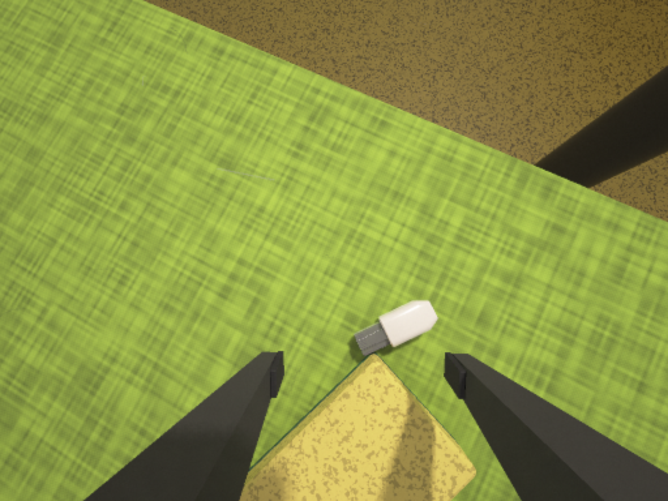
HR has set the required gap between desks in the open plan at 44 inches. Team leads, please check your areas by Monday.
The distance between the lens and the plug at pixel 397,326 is 6.1 inches.
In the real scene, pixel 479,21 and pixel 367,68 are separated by 16.3 inches, point to point.
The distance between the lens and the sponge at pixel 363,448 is 5.3 inches.
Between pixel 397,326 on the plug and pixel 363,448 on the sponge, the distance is 2.2 inches.
